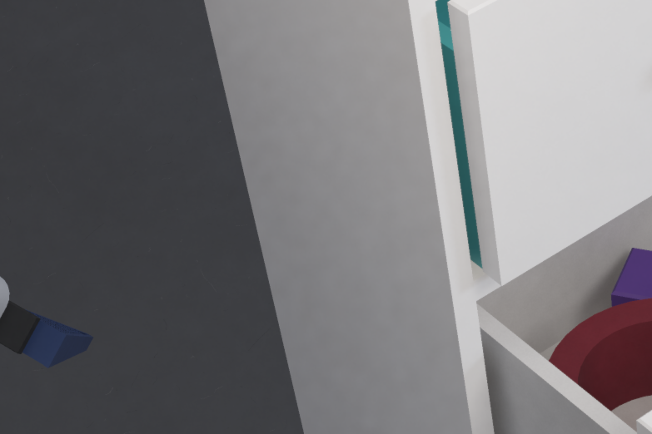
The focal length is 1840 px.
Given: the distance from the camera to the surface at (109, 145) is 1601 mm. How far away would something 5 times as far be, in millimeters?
That comes to 8005 mm.
